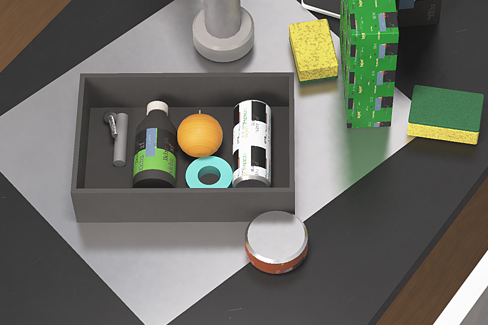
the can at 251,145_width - 0.05 metres
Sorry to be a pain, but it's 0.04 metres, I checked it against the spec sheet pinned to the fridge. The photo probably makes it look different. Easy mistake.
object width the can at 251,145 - 0.04 metres
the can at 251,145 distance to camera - 1.72 metres
